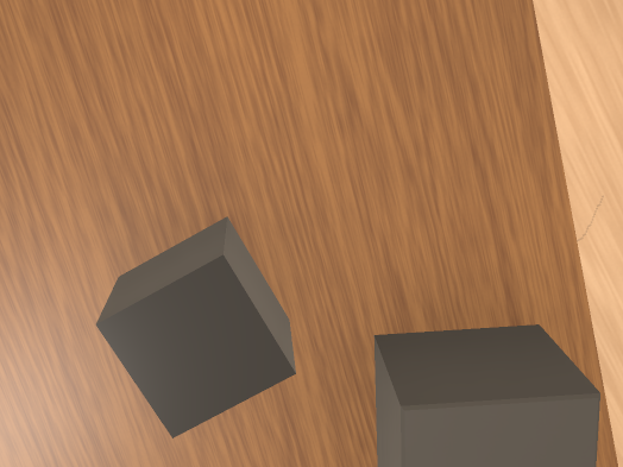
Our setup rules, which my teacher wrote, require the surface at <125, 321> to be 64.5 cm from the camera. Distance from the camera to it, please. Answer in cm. 19
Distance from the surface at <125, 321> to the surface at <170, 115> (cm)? 5.7
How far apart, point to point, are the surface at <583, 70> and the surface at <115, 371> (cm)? 15.2
